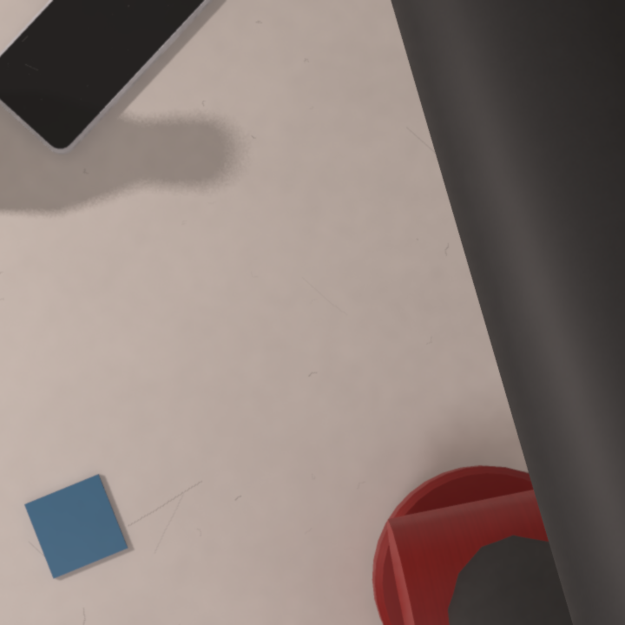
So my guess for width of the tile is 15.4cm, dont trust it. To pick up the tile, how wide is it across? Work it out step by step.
Depth ≈ 90.6 cm
Endpoints: (38, 541), (113, 511)
Apparent span = sqrt((113 - 38)^2 + (541 - 511)^2) = 81 px
Focal length ≈ 1580 px
Physical span = depth * apparent span / focal length = 90.6 * 81 / 1580 = 4.6 cm
